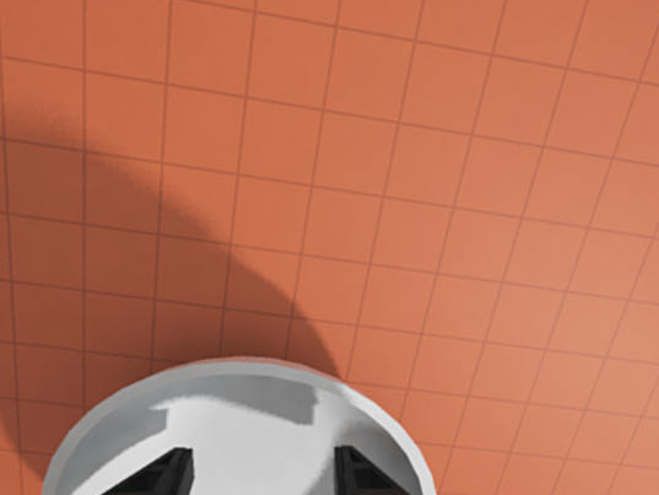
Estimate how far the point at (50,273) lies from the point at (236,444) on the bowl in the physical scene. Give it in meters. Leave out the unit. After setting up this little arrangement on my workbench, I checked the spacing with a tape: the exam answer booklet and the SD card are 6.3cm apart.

0.07

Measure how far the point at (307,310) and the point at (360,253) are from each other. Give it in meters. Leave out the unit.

0.022

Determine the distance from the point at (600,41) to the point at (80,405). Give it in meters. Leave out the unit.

0.167

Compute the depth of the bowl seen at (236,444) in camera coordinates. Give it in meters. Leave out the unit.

0.128

